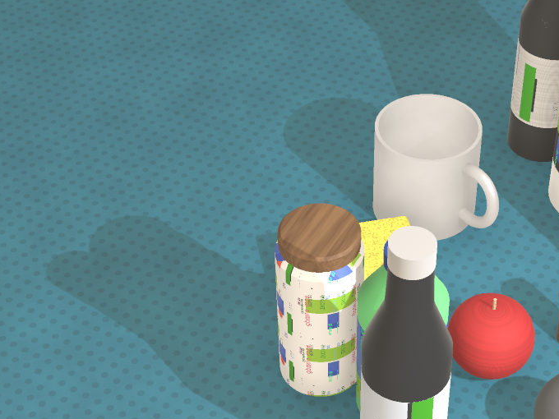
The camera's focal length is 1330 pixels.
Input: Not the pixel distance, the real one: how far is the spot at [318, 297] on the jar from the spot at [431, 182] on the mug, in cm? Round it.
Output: 20 centimeters.
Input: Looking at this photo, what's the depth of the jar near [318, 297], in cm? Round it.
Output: 93 centimeters.
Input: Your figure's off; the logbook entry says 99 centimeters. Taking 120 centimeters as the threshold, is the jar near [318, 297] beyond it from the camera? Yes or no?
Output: No.
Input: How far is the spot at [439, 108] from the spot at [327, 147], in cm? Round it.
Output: 14 centimeters.
